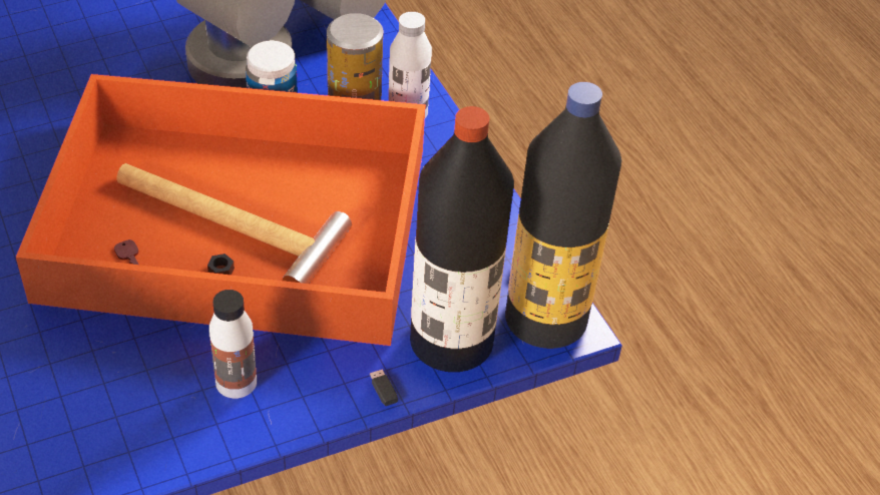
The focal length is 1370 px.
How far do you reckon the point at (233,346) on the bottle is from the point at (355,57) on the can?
43 cm
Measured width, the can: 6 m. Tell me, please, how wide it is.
It looks closer to 6 cm, so I'd double-check that 6 m.
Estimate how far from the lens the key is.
154 cm
